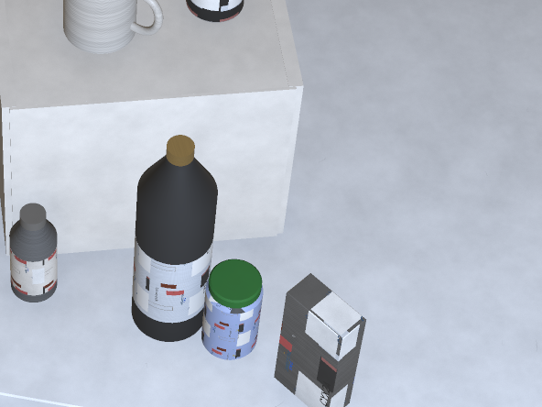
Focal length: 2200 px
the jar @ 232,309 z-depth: 2.46 m
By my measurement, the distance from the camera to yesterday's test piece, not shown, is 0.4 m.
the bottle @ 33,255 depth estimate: 2.5 m
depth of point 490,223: 2.7 m
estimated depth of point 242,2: 2.49 m
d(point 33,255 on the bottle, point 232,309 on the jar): 0.24 m
